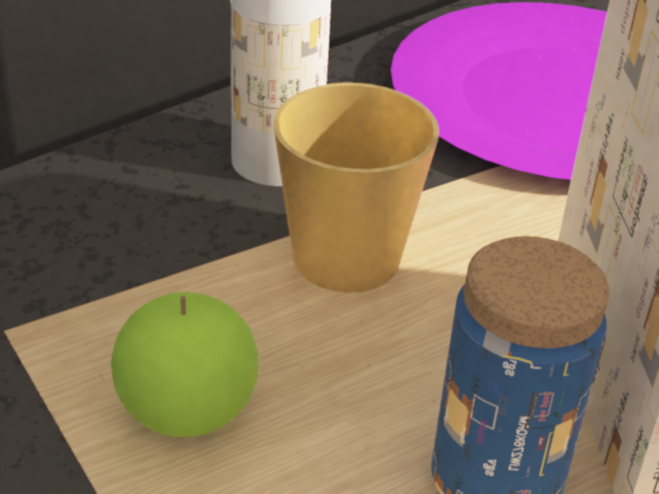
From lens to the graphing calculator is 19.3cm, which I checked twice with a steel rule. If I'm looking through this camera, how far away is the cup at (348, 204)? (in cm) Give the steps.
True span: about 11.8 cm
Endpoints: (309, 281), (369, 84)
Span in the image = sqrt((369 - 309)^2 + (281 - 84)^2) = 206 px
Focal length: about 1160 px
Depth = focal length * true span / span in the image = 1160 * 11.8 / 206 = 66.4 cm
